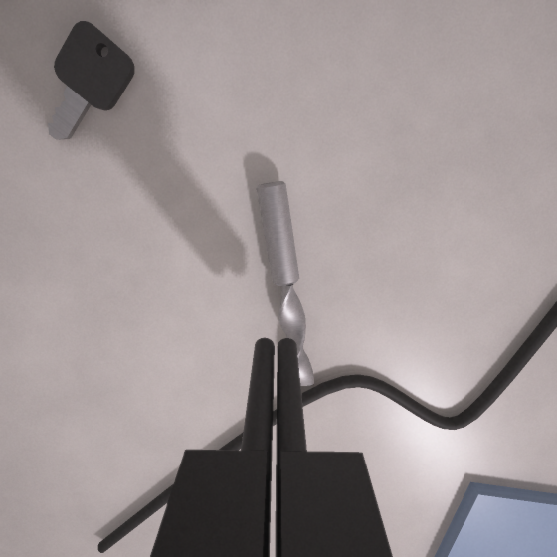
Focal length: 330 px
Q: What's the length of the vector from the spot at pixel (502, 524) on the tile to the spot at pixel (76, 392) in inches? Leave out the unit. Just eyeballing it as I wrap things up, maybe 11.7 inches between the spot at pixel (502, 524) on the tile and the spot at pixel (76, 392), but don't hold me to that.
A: 9.1
